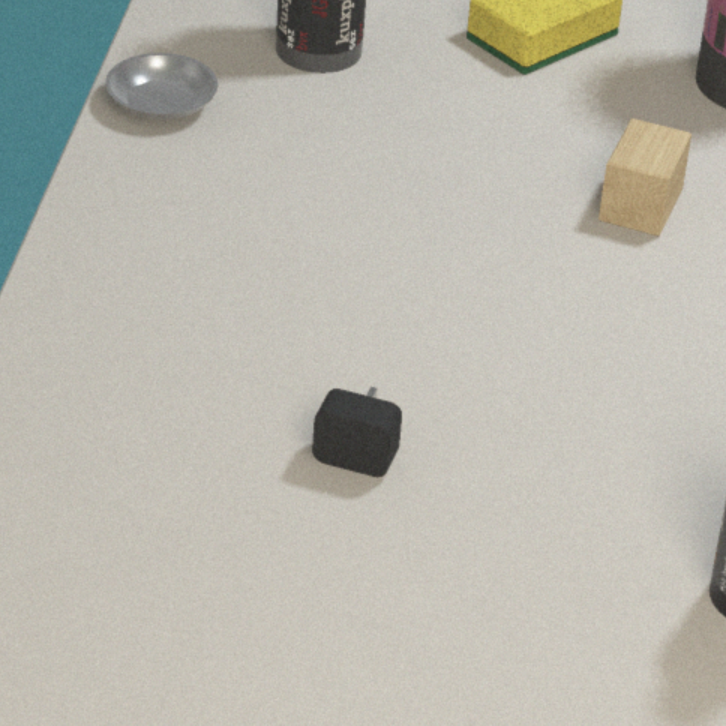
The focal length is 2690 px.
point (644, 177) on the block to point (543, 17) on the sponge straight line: 0.21 metres
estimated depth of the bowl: 1.85 metres
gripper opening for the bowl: 0.07 metres
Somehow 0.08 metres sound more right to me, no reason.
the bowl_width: 0.07 metres
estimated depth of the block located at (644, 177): 1.73 metres
